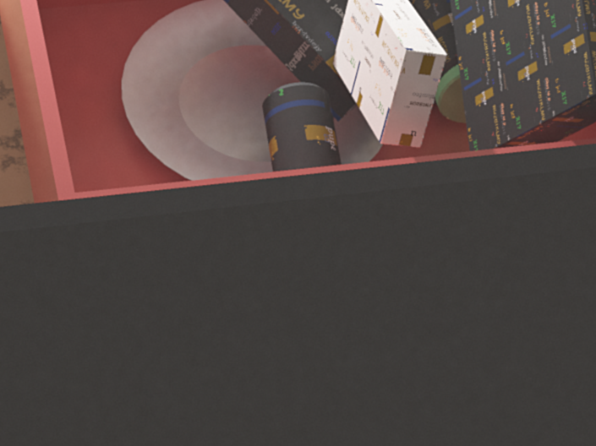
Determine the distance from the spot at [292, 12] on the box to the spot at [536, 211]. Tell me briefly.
Roughly 0.55 meters.
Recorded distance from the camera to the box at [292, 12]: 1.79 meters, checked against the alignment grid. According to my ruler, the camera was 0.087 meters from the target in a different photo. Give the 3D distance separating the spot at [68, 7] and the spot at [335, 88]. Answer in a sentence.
I get 0.3 meters.
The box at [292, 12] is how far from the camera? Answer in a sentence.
You said it's 1.79 meters.
